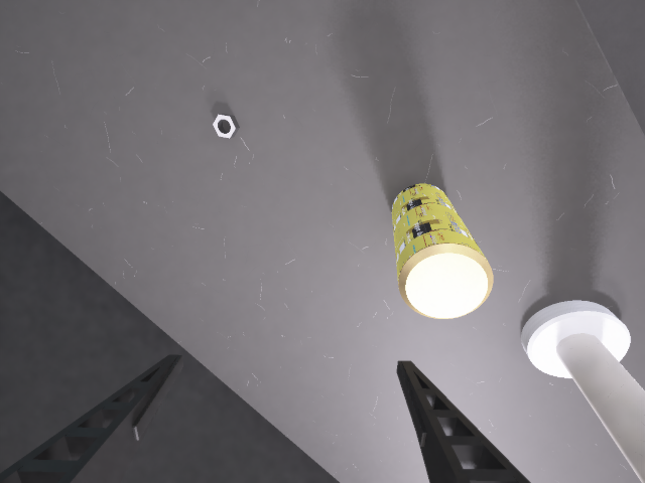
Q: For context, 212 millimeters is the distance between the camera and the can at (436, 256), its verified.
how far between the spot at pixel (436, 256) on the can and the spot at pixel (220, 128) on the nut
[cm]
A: 28.5 cm.
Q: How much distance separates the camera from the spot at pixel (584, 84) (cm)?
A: 29 cm.
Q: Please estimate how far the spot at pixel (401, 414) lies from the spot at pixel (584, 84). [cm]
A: 51.8 cm.
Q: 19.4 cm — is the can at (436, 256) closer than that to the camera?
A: No.
